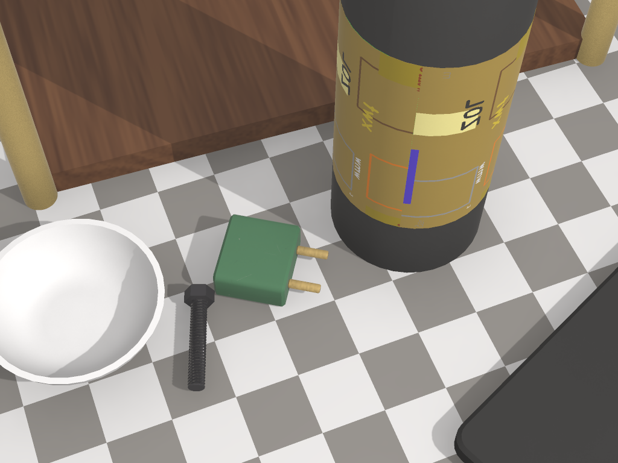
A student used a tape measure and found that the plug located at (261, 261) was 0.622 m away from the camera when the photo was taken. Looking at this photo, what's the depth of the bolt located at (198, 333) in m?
0.609 m
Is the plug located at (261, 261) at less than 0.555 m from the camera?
Nope
